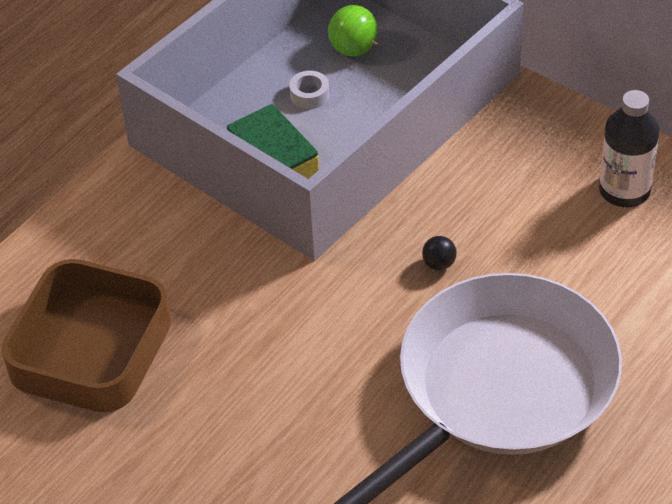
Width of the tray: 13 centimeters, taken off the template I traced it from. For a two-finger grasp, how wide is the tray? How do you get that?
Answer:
True size ≈ 13.0 cm (given)
So the width is 13.0 cm.
